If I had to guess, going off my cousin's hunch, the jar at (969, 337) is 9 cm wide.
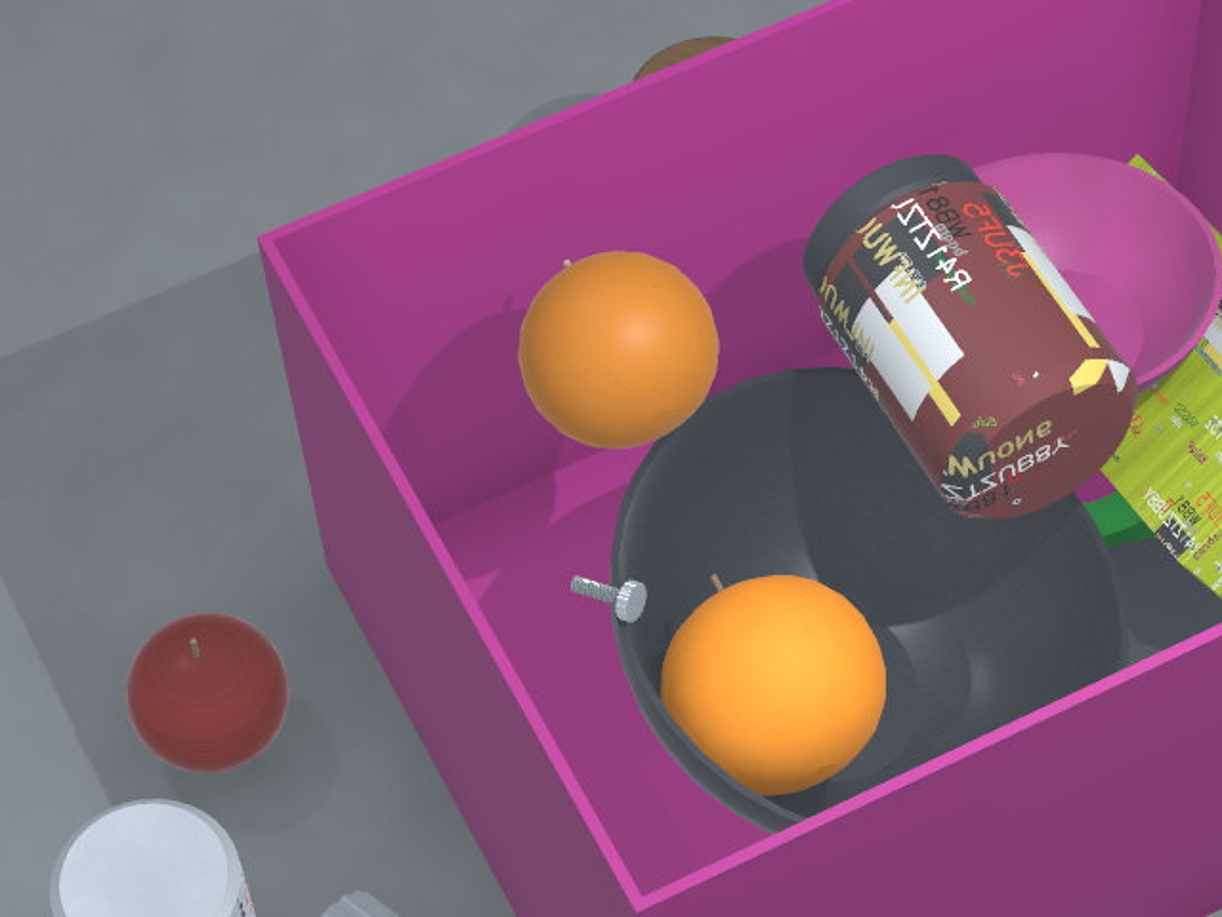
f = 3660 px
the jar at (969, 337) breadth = 8 cm
